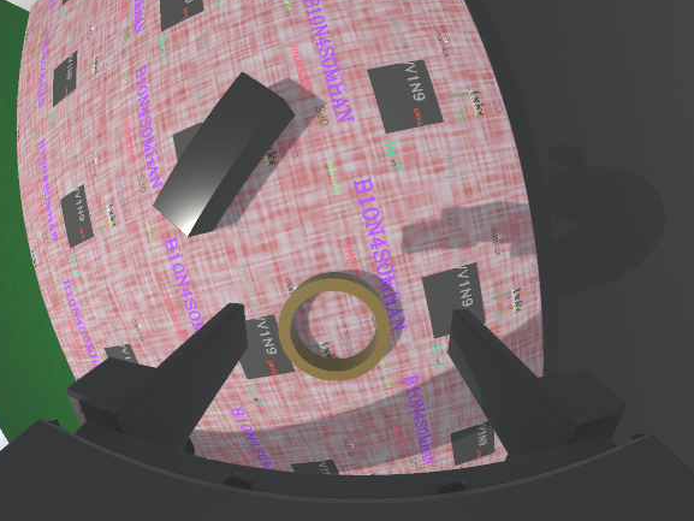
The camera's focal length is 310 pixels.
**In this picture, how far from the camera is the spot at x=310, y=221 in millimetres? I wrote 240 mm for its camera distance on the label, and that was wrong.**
269

